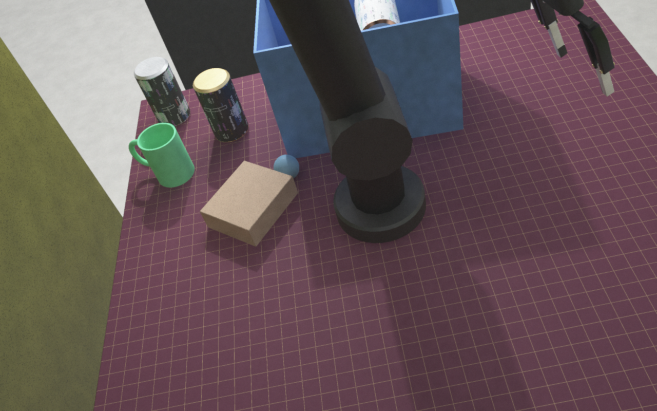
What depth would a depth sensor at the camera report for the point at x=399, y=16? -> 1091 millimetres
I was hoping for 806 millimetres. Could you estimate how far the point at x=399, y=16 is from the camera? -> 1091 millimetres
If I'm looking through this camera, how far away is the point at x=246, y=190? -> 978 millimetres
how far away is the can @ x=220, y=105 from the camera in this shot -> 1063 millimetres
